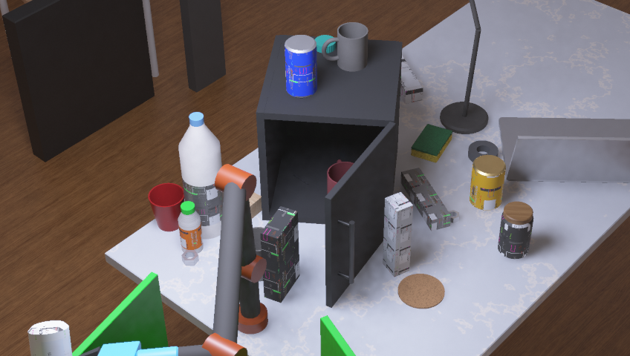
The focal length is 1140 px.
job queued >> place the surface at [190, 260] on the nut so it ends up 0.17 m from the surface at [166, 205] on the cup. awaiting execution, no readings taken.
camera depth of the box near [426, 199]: 2.58 m
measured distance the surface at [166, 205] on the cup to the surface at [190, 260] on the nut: 0.18 m
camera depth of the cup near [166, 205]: 2.59 m
